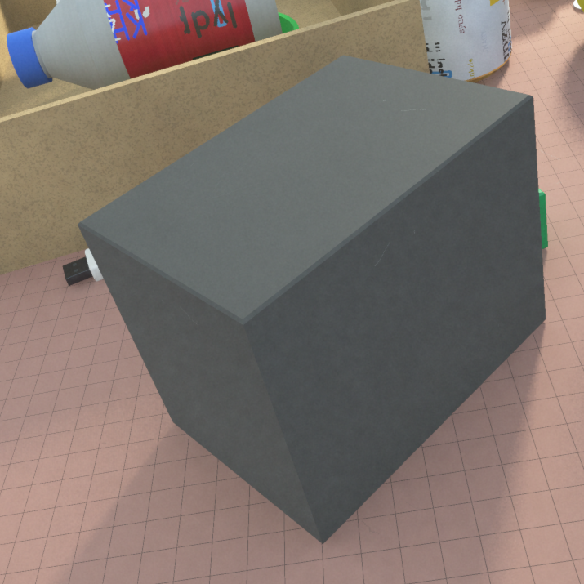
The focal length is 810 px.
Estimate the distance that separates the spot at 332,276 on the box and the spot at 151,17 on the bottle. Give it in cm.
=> 25.7
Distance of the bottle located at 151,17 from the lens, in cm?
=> 40.3
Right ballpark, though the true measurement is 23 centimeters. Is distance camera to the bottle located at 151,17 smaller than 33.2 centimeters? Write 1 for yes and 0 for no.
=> 1
